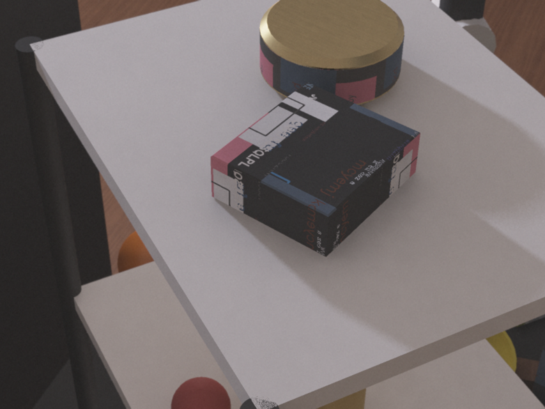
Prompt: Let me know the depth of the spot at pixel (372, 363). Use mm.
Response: 492

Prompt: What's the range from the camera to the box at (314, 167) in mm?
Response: 550

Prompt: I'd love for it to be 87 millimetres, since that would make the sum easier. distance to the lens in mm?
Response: 550

